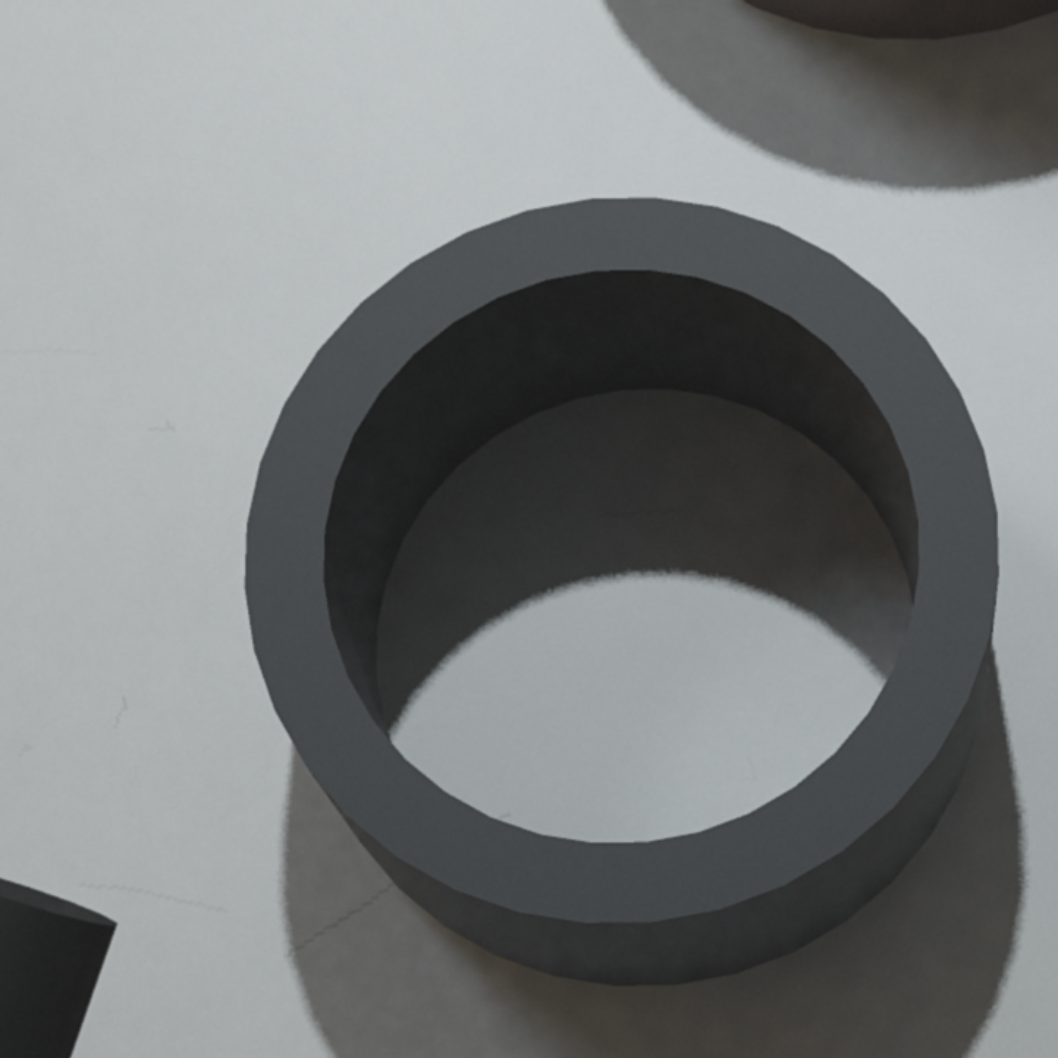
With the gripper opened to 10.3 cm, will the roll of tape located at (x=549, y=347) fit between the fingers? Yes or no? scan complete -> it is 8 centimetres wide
yes

